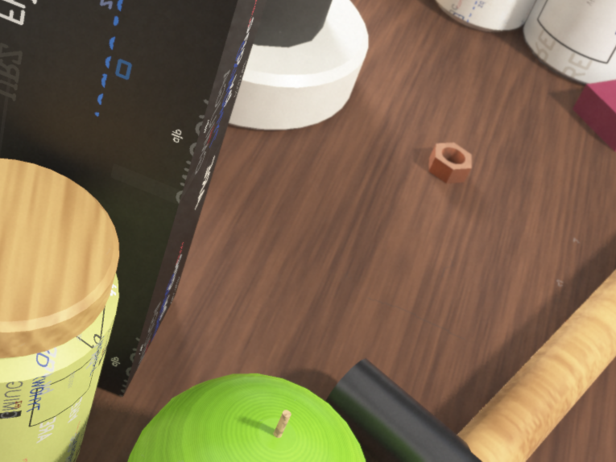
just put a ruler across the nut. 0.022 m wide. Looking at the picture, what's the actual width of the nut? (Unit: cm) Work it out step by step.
Real size = 2.2 cm, as given
No estimate is needed, so the answer is 2.2 cm.
